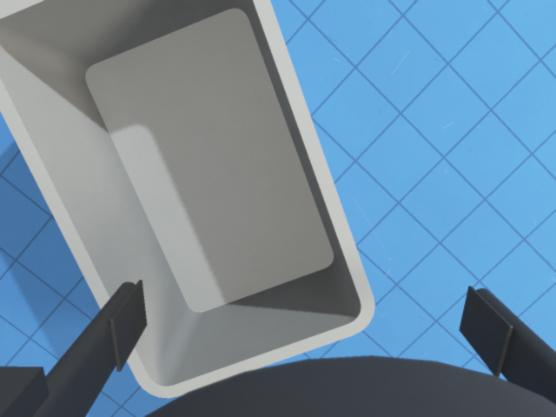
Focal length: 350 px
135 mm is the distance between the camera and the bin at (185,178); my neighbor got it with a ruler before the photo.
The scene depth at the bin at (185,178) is 135 mm.
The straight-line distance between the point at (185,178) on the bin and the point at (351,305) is 78 mm.
